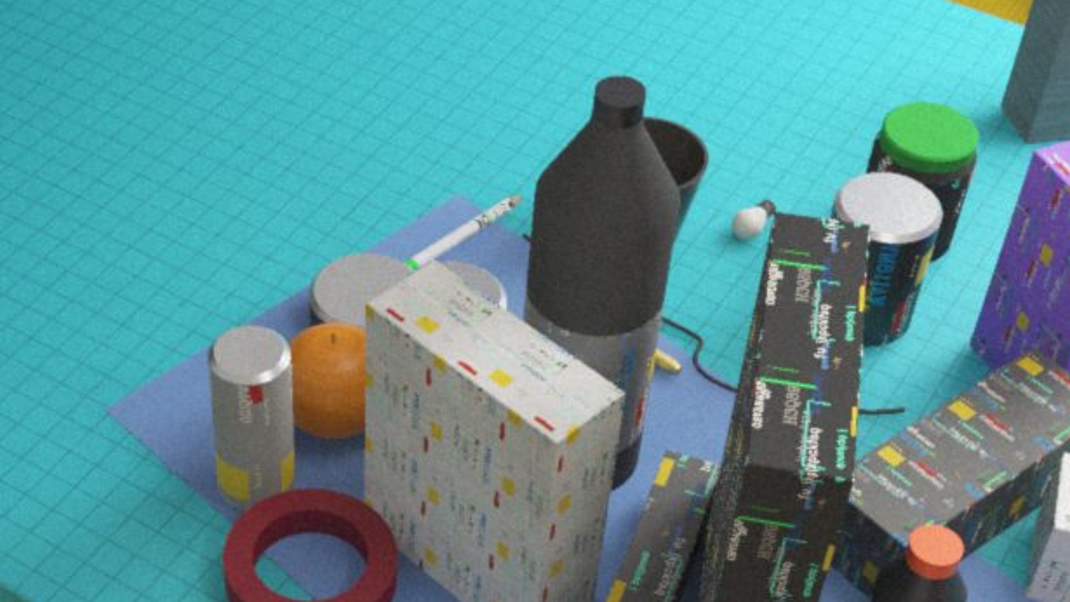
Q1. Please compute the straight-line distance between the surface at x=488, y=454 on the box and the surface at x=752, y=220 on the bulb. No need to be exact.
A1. 45 centimetres

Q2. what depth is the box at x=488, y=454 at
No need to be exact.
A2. 113 centimetres

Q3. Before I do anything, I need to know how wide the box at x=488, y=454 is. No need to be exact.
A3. 19 centimetres

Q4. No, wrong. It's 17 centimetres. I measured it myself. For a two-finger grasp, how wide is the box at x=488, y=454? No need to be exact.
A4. 17 centimetres

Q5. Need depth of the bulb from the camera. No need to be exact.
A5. 134 centimetres

